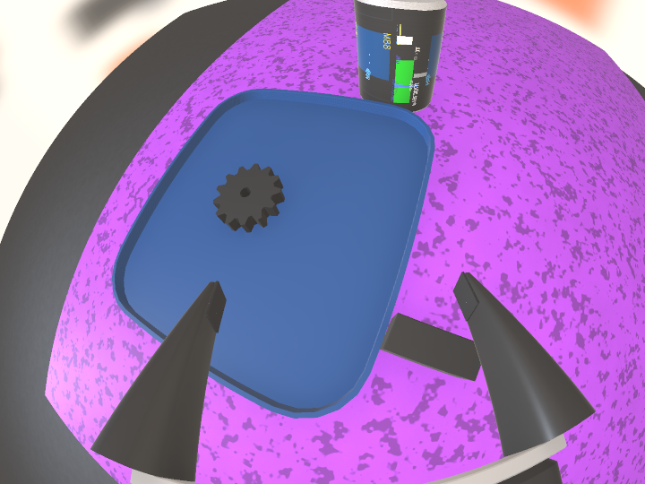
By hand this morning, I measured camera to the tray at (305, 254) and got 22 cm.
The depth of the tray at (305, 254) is 22 cm.
